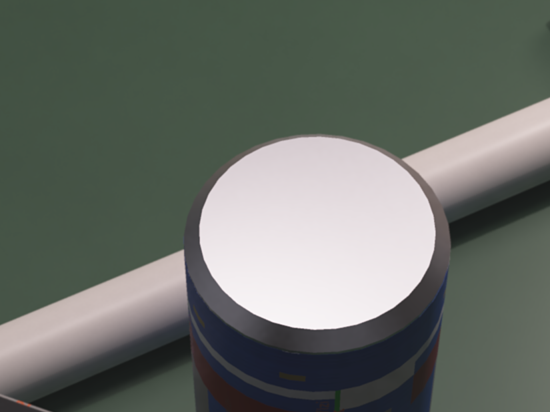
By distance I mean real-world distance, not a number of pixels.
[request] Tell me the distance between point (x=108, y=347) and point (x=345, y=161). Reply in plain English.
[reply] That's roughly 124 mm.
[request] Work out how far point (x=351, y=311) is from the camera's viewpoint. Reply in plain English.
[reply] Close to 444 mm.
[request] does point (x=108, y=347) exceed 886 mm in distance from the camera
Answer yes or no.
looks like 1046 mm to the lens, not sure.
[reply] No.
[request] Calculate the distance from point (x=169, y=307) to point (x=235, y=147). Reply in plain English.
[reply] Looks like 84 mm.
